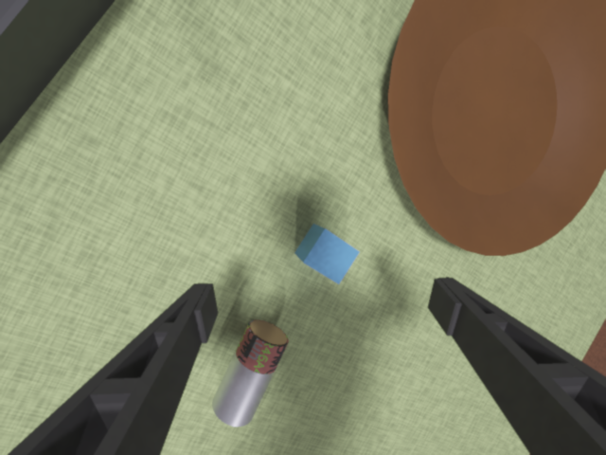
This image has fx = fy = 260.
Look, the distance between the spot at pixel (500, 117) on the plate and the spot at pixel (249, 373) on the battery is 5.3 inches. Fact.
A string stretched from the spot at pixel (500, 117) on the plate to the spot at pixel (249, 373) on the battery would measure 5.3 inches.
